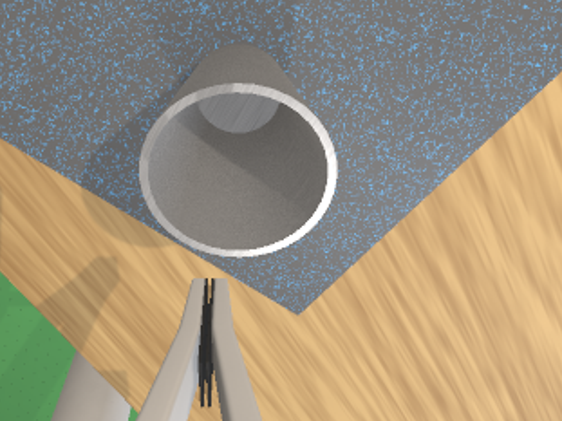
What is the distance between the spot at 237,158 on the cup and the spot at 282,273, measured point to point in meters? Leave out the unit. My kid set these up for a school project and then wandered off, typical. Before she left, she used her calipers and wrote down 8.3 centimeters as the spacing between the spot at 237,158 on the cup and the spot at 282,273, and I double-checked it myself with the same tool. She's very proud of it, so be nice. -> 0.083
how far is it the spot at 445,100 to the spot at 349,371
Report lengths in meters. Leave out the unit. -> 0.165
